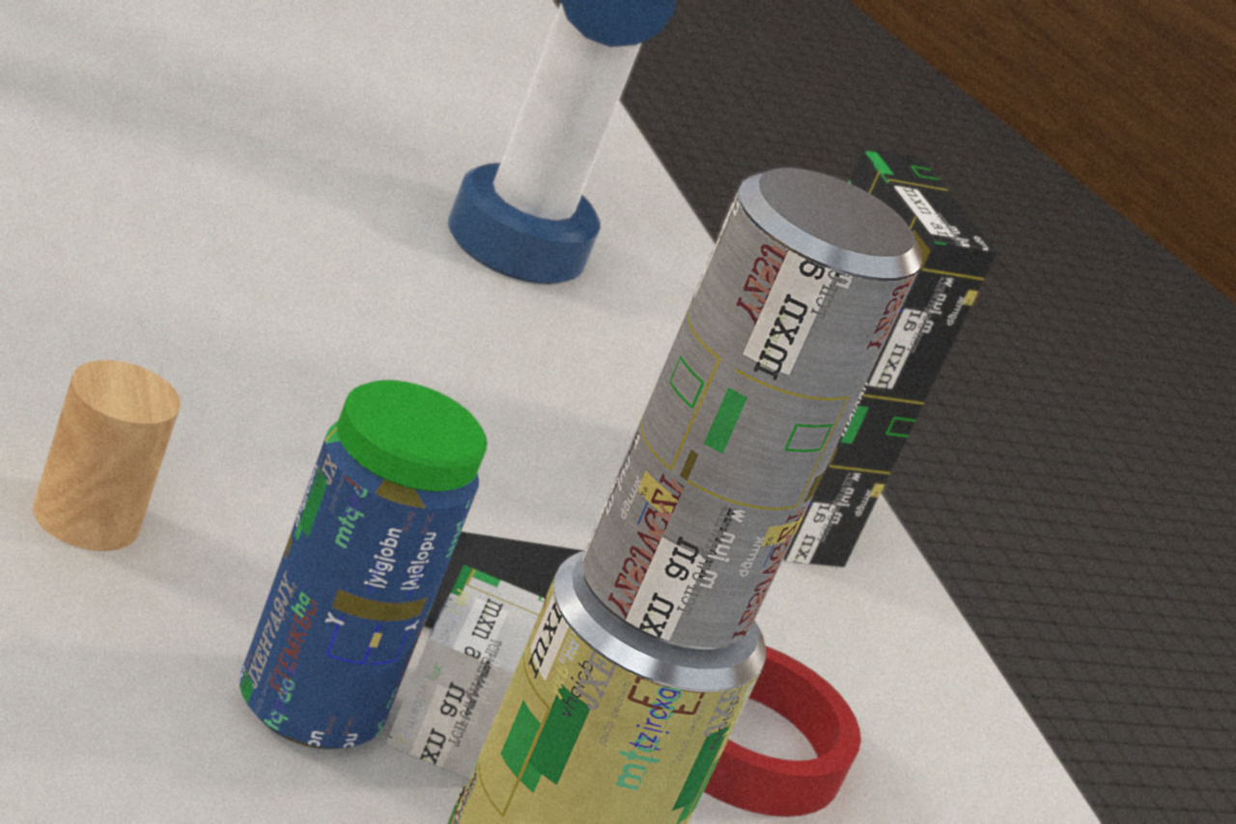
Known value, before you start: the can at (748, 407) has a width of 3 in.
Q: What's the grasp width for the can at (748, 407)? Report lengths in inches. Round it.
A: 3 in
